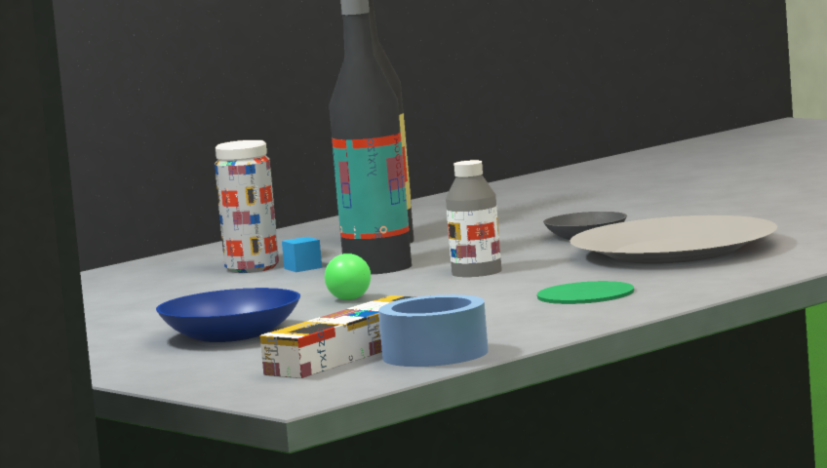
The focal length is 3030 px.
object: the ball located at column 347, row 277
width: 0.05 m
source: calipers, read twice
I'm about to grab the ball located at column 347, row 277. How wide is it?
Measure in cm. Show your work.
Real size = 5.0 cm (from the question)
Answer: 5.0 cm
